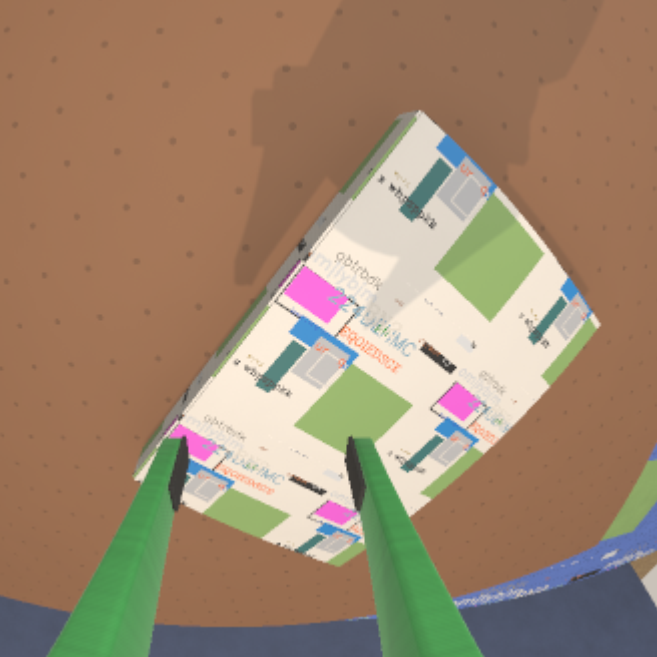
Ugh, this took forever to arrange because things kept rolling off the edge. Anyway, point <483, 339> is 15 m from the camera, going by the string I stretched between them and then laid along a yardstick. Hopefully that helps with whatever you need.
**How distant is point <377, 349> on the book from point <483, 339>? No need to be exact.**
4 cm.

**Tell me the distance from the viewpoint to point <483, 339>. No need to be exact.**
It looks closer to 15 cm, so I'd double-check that 15 m.

